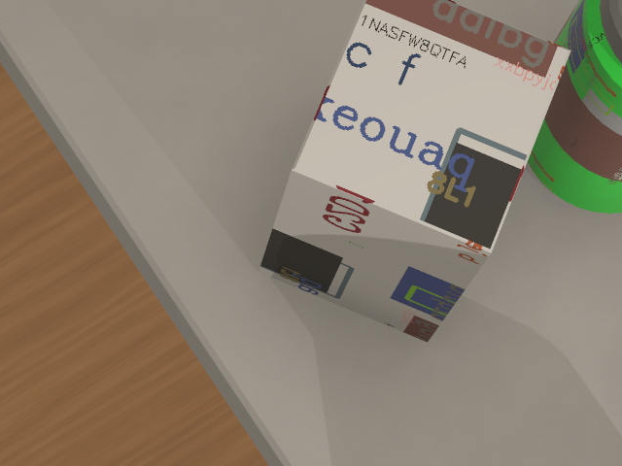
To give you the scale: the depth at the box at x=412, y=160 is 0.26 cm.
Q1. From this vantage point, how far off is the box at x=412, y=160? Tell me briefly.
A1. 0.26 cm can't be right. It looks like about 64.9 cm.

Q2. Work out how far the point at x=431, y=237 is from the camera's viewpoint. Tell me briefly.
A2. Looks like 65.2 cm.

